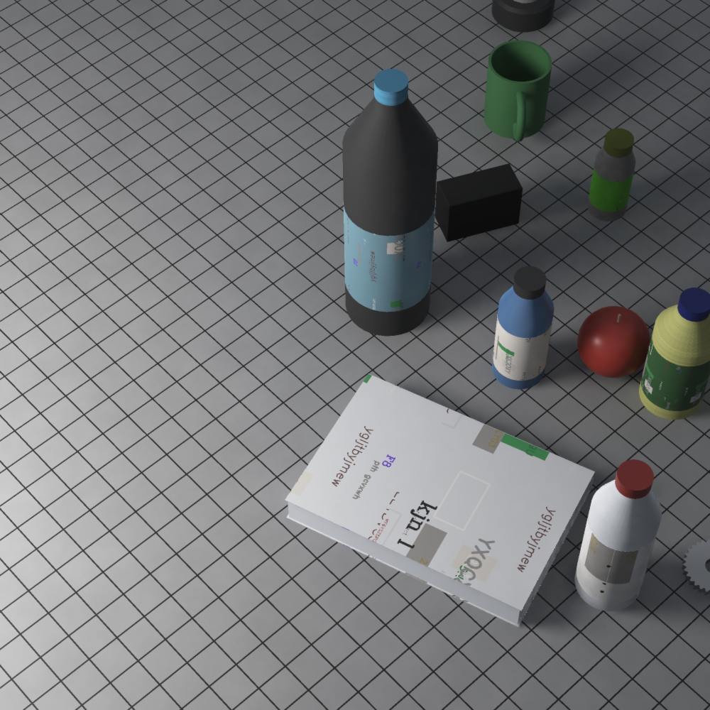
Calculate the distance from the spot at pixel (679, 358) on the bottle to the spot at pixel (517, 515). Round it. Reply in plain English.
I get 0.2 metres.
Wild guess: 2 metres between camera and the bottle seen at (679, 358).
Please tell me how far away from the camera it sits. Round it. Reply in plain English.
Maybe 1.4 metres.
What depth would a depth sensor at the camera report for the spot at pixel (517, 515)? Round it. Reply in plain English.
That's 1.4 metres.
